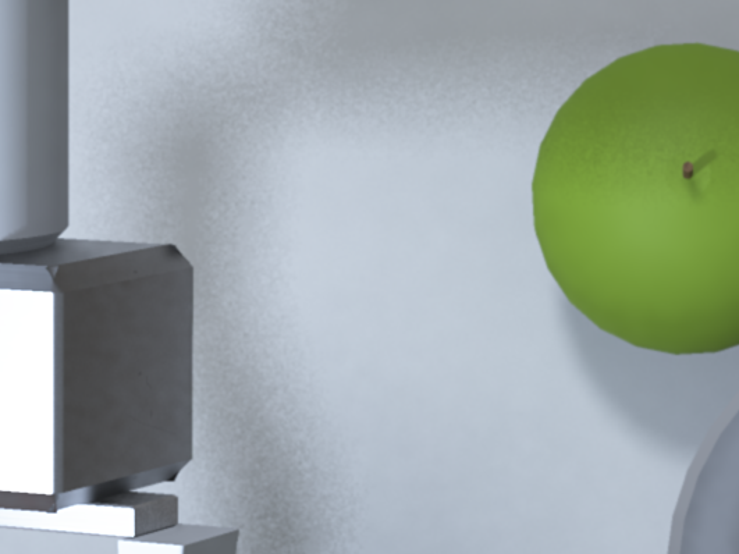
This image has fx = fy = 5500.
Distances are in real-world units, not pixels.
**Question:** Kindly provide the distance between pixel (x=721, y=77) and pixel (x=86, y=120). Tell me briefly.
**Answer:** Around 6.8 inches, point to point.

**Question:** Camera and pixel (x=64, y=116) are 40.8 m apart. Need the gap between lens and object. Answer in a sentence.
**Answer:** I think there's been a mix-up: it looks like 40.8 inches, not 40.8 m.

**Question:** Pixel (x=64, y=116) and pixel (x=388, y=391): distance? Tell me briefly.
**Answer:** Just about 14.4 inches.

